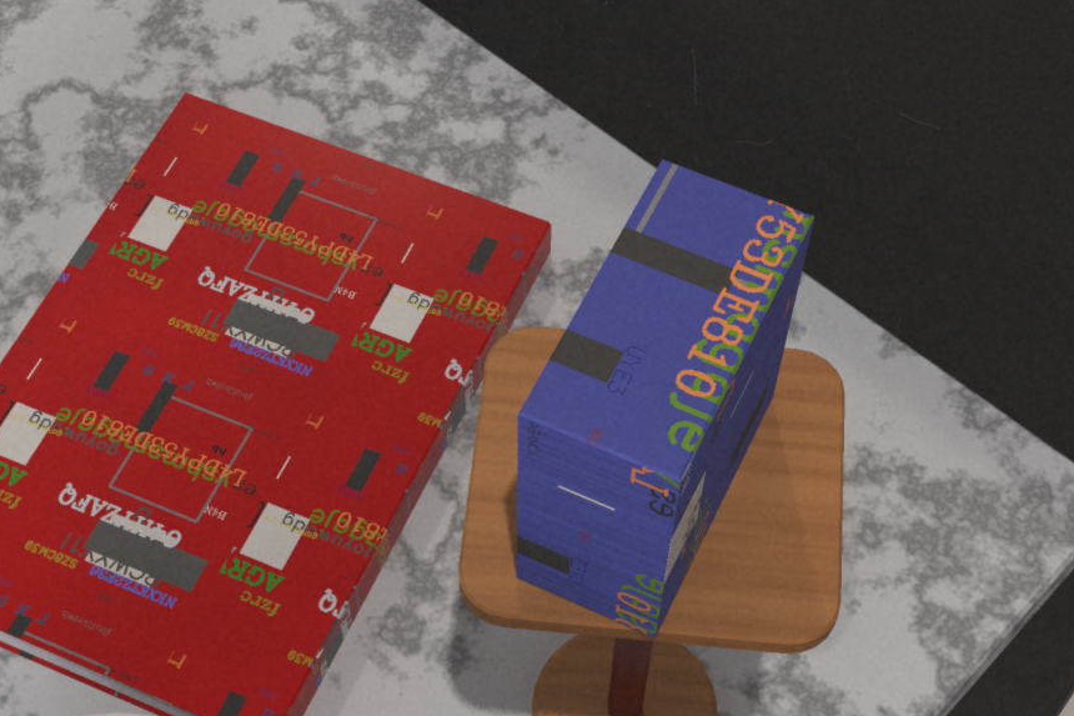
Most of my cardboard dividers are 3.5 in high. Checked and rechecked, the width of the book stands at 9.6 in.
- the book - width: 9.6 in
